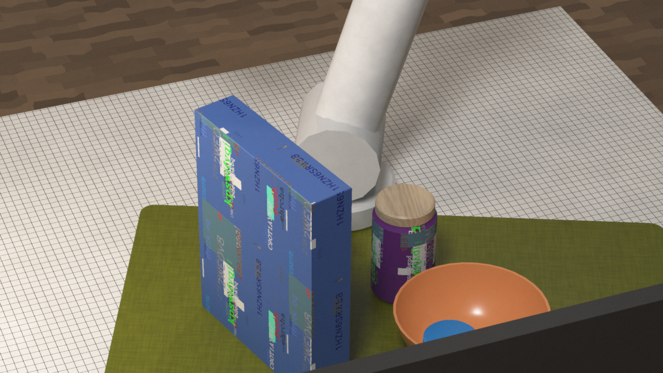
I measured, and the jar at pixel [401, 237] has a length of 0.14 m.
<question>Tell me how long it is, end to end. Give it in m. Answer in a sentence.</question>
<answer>It's 0.14 m long.</answer>
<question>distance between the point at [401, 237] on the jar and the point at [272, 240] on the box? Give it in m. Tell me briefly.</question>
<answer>0.24 m</answer>
